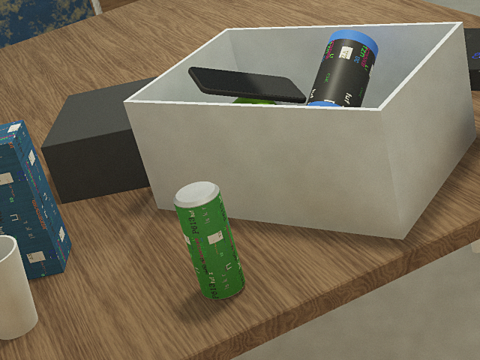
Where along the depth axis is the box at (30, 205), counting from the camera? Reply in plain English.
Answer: 1.081 m or so.
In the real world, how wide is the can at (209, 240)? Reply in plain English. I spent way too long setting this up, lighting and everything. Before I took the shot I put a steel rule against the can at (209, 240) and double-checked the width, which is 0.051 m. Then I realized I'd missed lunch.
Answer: 0.051 m
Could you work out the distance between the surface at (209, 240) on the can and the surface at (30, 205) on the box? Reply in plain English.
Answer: 0.268 m
